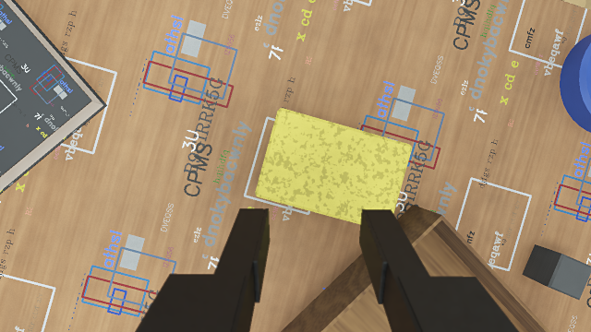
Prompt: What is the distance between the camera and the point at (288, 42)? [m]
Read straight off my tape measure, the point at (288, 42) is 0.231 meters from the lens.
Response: 0.231

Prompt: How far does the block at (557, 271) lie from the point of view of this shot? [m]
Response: 0.218

